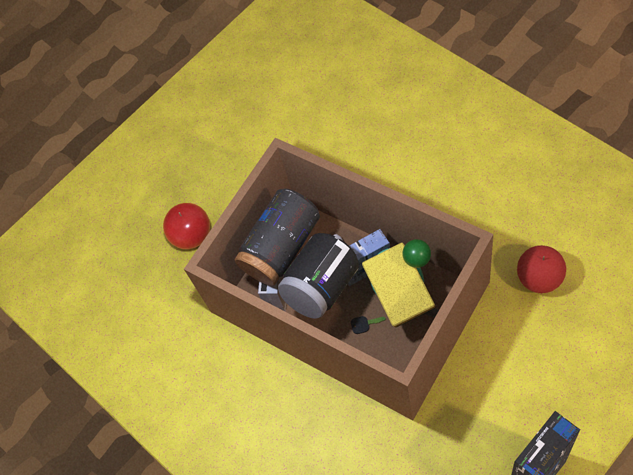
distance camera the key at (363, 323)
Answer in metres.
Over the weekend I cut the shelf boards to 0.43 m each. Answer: The depth is 1.45 m.
